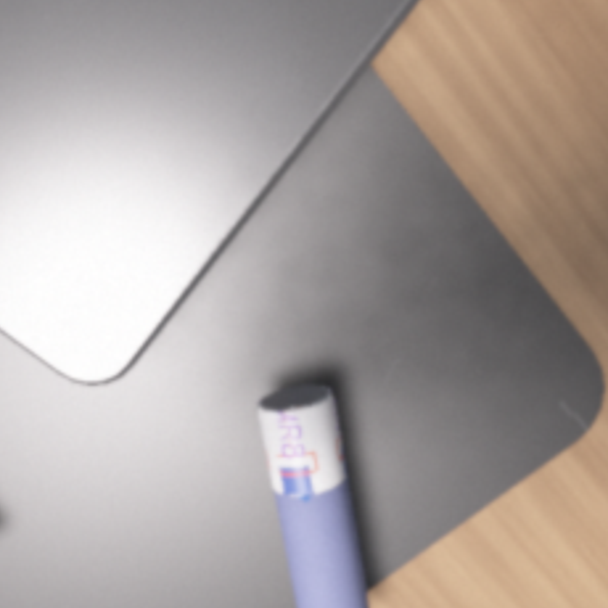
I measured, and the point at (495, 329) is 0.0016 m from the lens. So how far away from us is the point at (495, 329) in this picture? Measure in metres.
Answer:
I think there's been a mix-up: it looks like 0.212 m, not 0.0016 m.
